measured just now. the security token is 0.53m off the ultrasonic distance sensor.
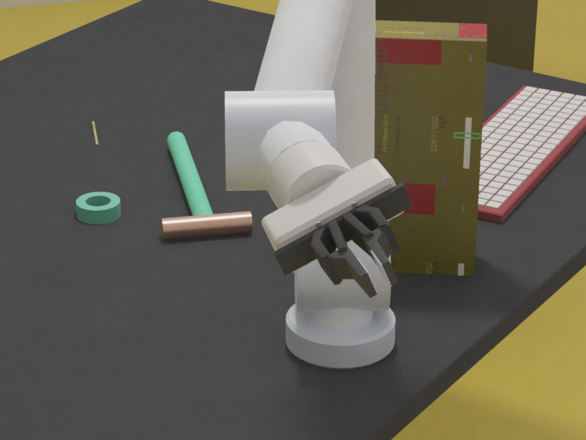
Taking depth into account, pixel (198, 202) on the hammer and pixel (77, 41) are 0.7m apart.
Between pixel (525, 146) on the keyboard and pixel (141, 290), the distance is 0.63m.
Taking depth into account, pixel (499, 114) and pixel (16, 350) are 0.87m apart.
